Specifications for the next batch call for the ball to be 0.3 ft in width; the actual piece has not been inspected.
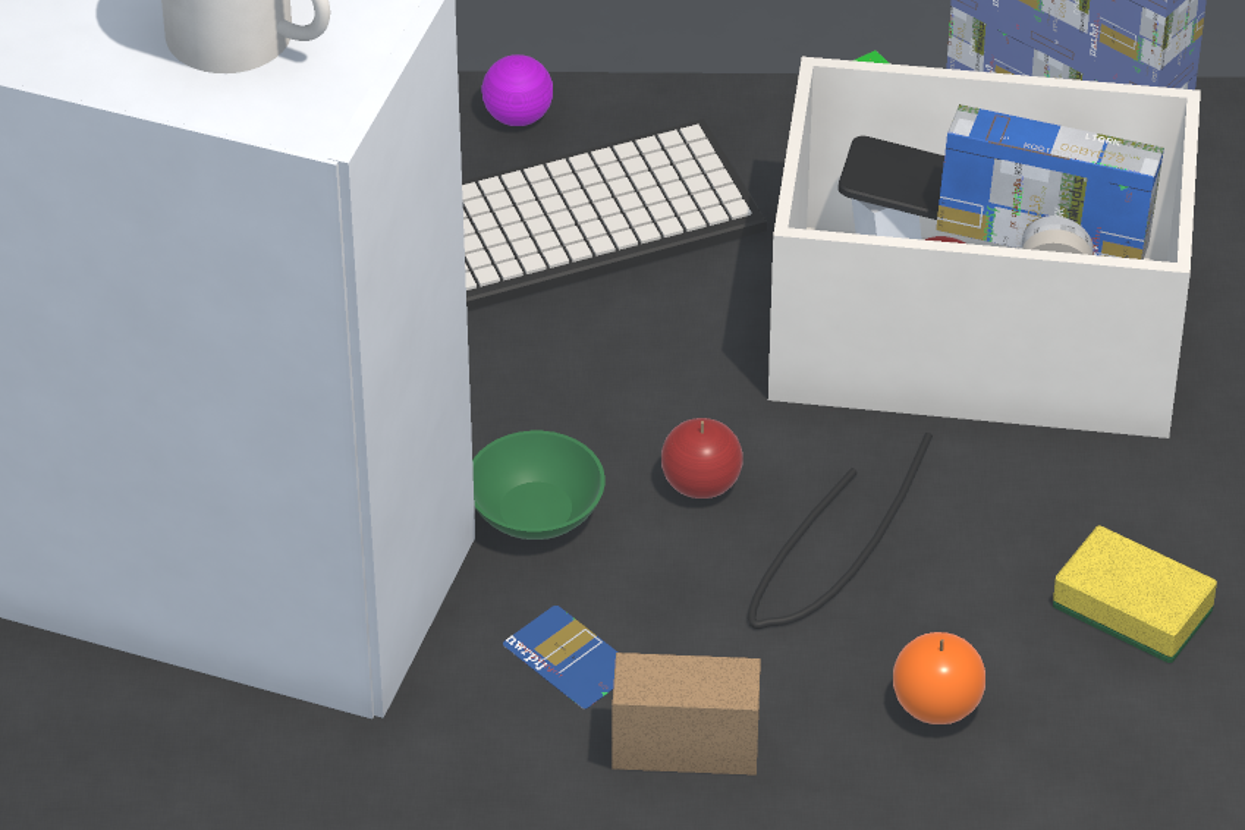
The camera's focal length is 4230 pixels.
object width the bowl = 0.3 ft.
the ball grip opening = 0.2 ft.
